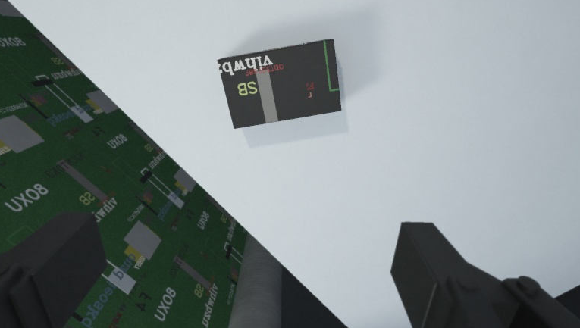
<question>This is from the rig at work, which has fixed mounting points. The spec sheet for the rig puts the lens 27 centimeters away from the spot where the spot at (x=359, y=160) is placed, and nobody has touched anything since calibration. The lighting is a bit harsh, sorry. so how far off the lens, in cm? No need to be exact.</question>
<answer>27 centimeters</answer>
